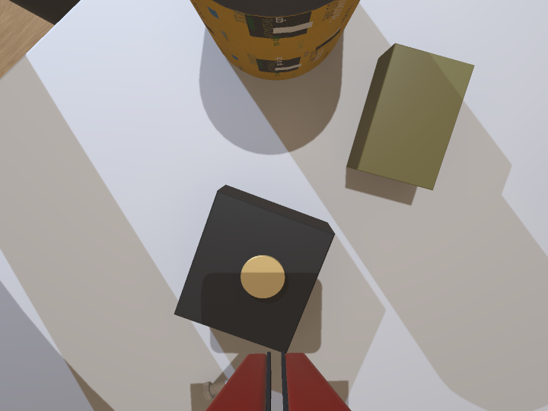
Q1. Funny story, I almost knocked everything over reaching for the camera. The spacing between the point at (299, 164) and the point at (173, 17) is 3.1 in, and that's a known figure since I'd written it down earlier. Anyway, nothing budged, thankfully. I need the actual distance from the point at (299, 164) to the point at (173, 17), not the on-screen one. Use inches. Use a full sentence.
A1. The point at (299, 164) and the point at (173, 17) are 3.1 in apart.

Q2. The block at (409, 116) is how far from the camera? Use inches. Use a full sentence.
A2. The distance from the camera to the block at (409, 116) is 5.3 in.

